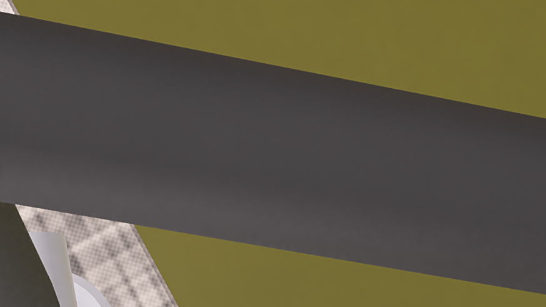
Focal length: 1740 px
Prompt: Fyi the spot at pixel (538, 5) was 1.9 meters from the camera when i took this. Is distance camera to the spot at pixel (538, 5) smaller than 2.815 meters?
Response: Yes.

